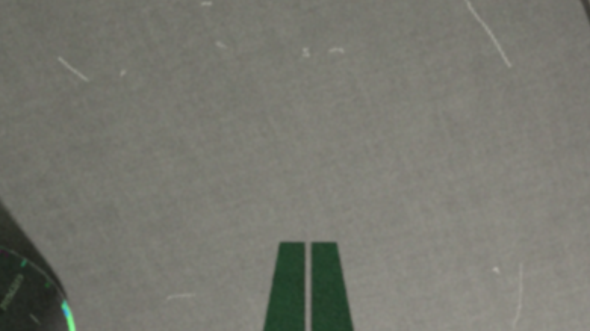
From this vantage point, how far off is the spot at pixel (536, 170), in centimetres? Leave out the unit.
27.3
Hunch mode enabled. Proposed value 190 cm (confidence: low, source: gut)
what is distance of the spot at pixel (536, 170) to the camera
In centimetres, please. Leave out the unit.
27.3
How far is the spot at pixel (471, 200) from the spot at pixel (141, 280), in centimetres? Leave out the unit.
12.1
